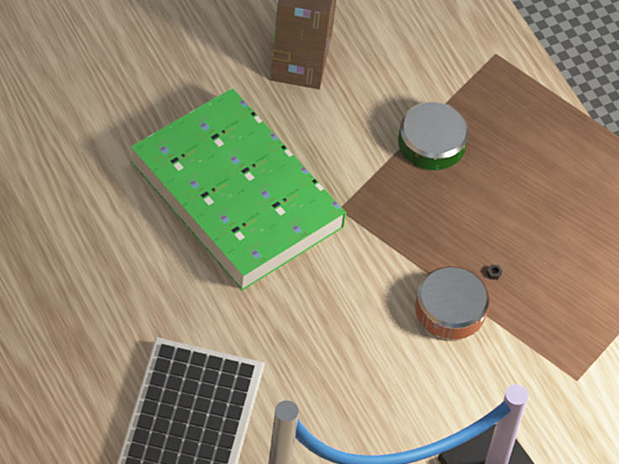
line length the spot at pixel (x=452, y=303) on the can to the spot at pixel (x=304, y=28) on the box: 0.39 m
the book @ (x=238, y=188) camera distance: 2.84 m
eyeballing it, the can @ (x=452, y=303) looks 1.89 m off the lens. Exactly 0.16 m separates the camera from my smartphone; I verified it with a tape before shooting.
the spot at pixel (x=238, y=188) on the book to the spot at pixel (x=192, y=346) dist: 0.22 m
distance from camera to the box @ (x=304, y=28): 2.88 m
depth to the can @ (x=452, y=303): 2.77 m
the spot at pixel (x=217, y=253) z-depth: 2.81 m
